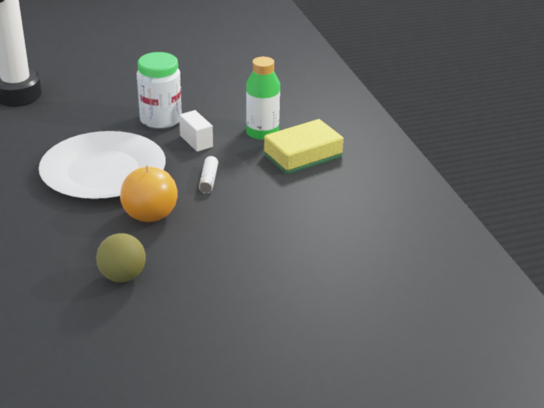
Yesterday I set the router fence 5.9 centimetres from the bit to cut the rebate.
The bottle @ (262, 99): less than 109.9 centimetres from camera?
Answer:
no
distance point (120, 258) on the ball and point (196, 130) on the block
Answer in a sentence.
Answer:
My estimate is 31.1 centimetres.
